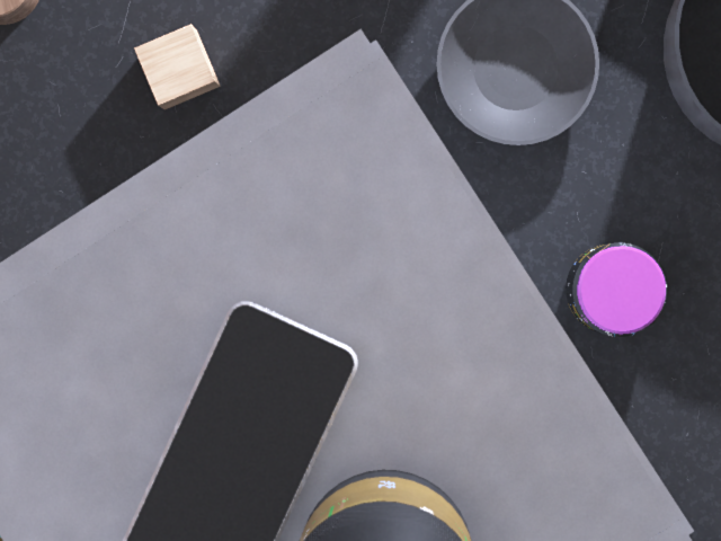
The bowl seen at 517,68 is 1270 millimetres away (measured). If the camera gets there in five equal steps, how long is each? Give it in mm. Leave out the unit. 254
